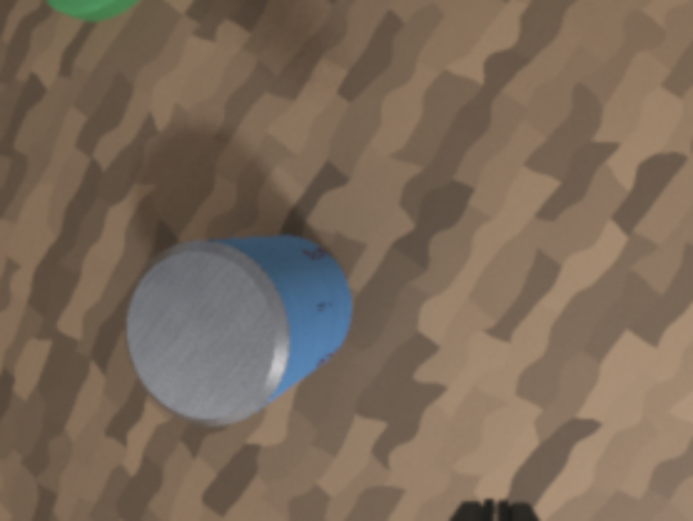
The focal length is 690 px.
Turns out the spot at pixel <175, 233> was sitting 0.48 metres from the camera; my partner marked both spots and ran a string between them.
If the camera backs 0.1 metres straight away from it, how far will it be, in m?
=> 0.58
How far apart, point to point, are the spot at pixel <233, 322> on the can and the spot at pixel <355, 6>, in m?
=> 0.238
